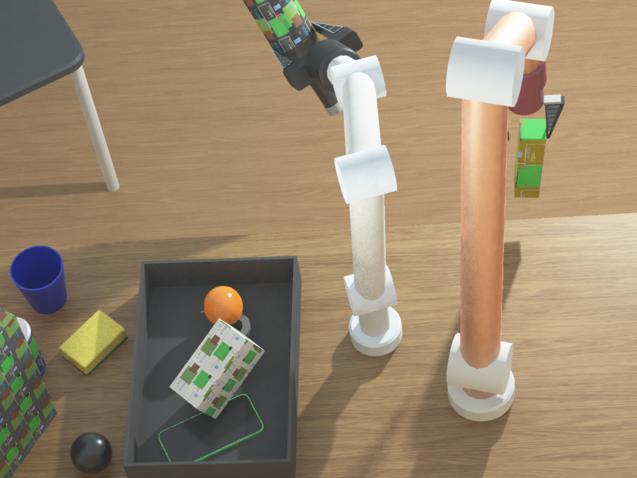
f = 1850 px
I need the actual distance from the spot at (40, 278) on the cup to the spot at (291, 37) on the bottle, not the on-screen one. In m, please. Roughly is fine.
0.6 m
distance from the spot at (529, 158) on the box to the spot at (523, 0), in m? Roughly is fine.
1.5 m
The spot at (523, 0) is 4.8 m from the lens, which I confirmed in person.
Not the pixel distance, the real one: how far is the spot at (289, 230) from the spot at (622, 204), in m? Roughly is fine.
0.8 m
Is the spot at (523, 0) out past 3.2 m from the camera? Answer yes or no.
yes
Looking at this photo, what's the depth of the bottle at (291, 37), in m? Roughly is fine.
3.3 m
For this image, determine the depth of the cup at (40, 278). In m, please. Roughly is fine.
3.4 m
